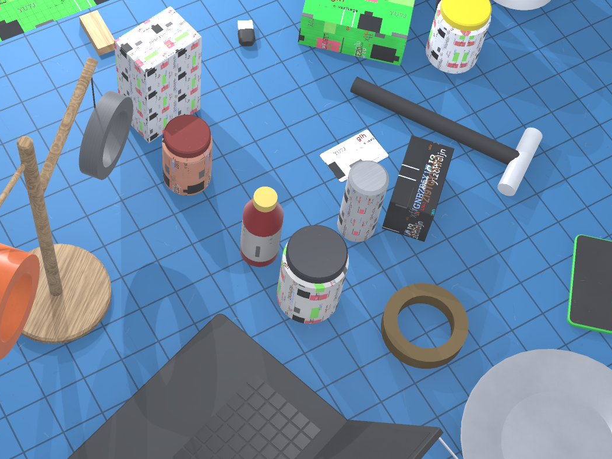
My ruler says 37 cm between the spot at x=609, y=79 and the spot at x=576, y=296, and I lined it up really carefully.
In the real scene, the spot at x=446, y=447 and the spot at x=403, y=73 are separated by 55 cm, point to point.
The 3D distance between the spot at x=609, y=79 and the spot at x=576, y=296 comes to 37 cm.
